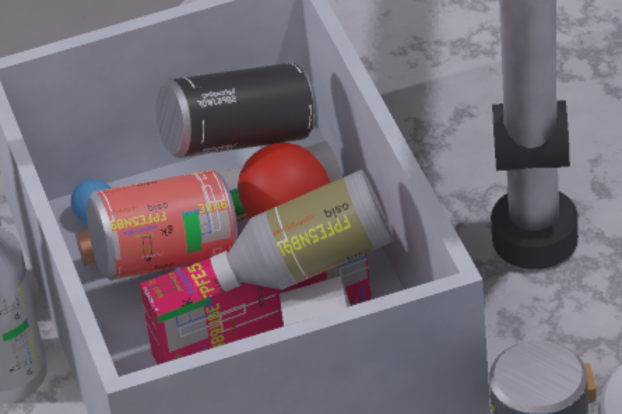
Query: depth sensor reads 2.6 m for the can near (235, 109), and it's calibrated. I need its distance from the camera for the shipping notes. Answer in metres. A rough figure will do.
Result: 2.6 m
